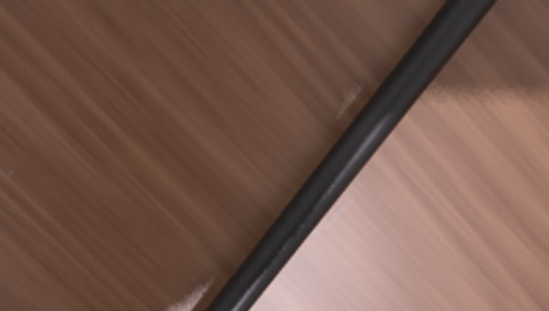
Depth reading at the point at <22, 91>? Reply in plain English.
Around 8.1 centimeters.

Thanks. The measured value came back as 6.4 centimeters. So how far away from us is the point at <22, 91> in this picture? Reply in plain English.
It's 6.4 centimeters away.

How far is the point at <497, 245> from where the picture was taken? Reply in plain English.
Depth: 7.3 centimeters.

